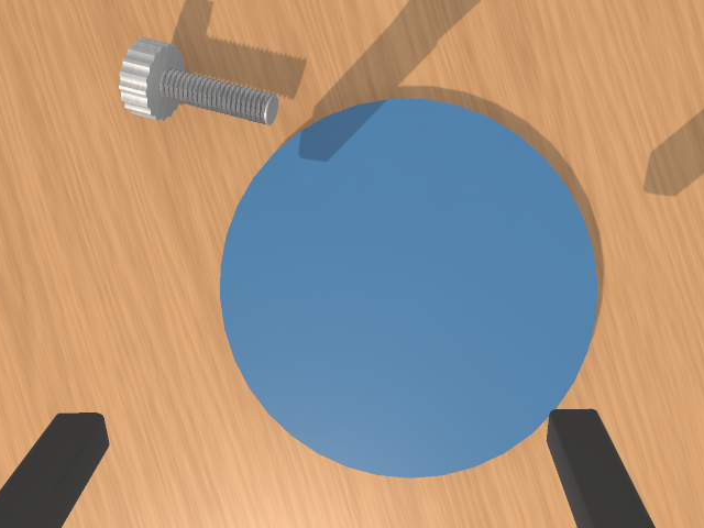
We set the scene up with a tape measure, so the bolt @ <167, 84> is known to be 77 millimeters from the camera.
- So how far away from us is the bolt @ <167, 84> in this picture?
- 77 millimeters
